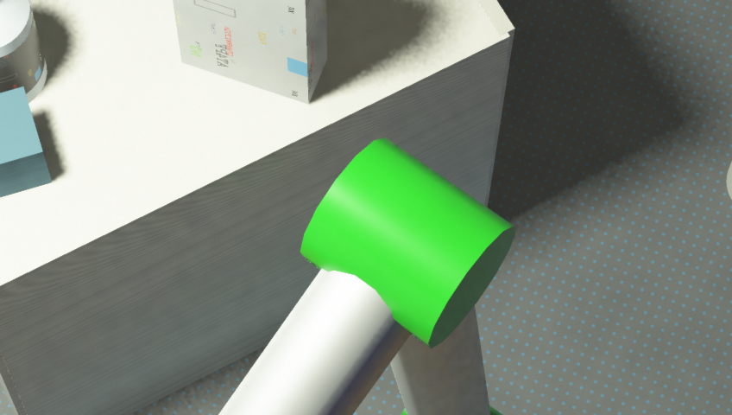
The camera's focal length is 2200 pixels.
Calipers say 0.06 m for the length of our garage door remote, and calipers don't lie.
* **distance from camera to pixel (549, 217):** 1.91 m
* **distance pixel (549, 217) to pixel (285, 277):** 0.28 m
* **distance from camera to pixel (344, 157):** 1.6 m
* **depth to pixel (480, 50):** 1.56 m
